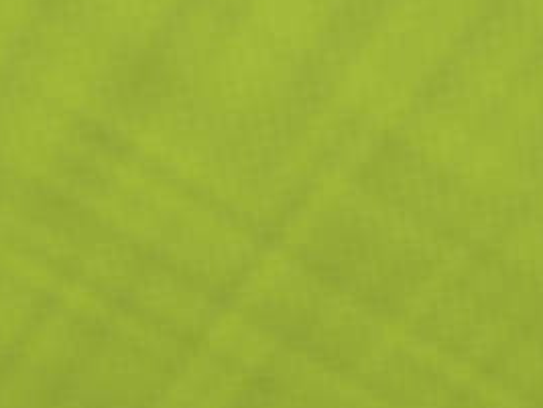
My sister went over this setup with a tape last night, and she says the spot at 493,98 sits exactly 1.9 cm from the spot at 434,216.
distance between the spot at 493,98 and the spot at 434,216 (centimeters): 1.9
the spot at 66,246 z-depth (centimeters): 17.4
